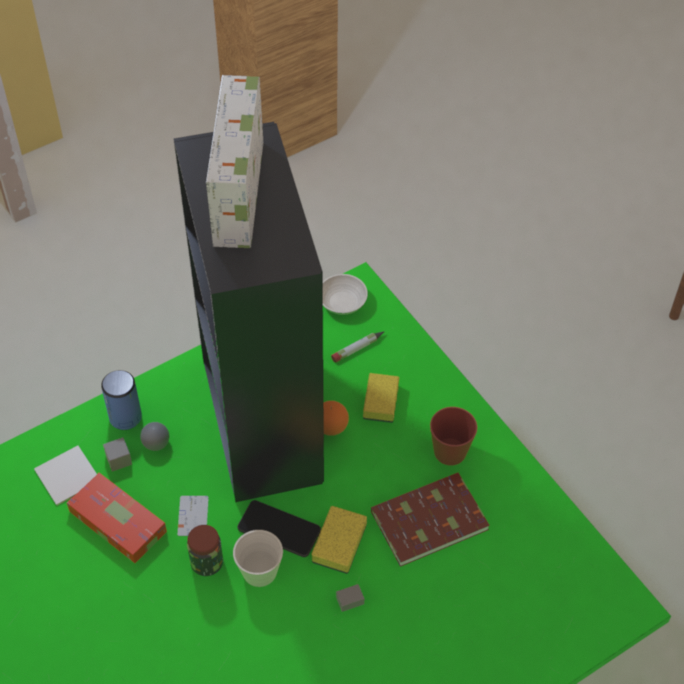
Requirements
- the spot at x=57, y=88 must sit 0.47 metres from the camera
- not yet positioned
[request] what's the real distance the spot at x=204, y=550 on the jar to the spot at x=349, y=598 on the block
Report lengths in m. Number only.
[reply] 0.28
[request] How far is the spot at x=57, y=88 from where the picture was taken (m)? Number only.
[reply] 4.13
